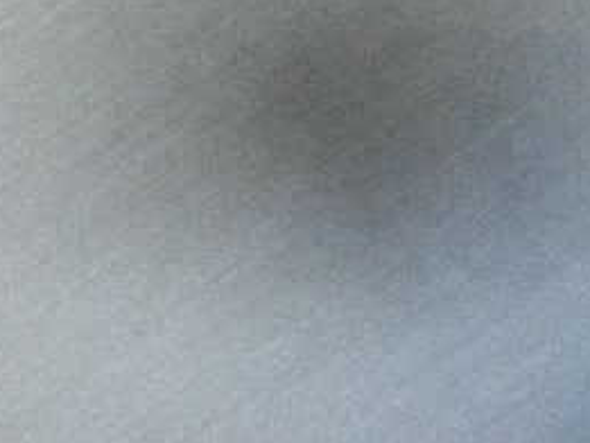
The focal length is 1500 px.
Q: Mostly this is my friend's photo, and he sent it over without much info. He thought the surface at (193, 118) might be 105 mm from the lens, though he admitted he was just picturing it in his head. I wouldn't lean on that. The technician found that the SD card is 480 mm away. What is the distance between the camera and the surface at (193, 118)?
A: 138 mm
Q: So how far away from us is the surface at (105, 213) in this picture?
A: 142 mm
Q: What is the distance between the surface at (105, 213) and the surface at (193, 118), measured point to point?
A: 13 mm
